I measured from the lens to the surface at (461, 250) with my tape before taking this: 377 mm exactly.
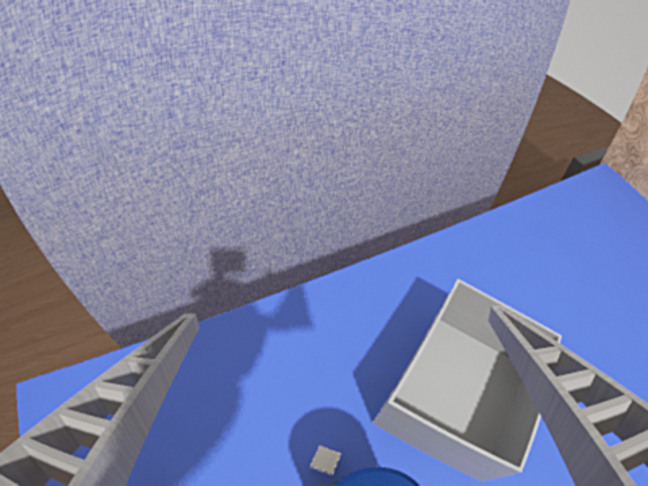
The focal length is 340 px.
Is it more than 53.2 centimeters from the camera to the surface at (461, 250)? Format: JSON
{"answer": false}

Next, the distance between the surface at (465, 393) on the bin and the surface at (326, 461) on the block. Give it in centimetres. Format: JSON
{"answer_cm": 13.3}

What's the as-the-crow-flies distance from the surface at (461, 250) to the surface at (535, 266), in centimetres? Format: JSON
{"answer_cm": 10.2}

